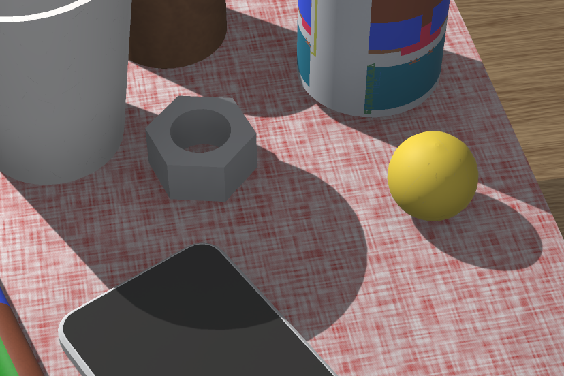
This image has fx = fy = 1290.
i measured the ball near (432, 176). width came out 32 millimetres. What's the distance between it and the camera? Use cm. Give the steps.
True span = 3.2 cm (your figure)
Edges: (393, 156), (472, 196)
Span in the image = sqrt((472 - 393)^2 + (196 - 156)^2) = 89 px
Distance from the camera = focal length * true span / span in the image = 1290 * 3.2 / 89 = 46.4 cm
